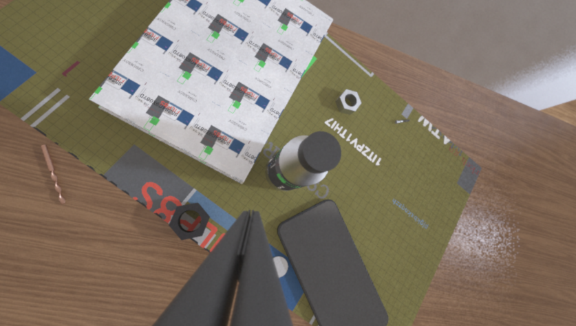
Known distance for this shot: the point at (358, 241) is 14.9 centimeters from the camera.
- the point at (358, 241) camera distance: 14.9 centimeters
